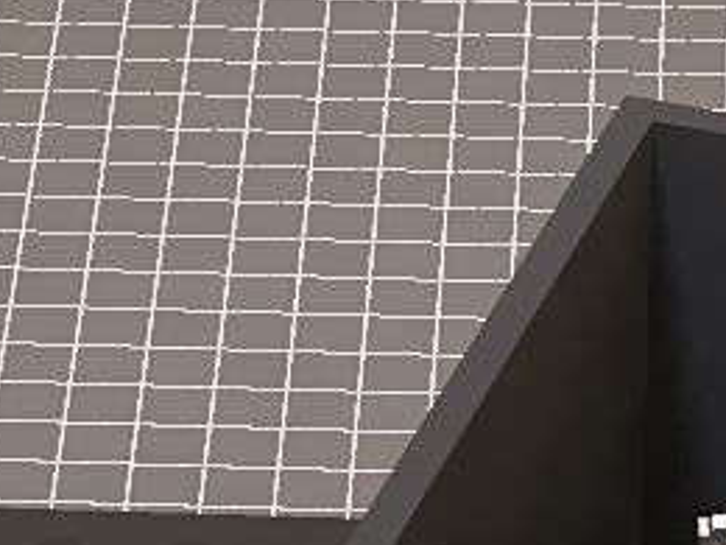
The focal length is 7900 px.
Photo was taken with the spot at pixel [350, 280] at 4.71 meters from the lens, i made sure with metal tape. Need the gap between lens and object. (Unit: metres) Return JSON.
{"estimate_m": 4.71}
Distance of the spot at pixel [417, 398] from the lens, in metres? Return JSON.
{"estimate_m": 4.6}
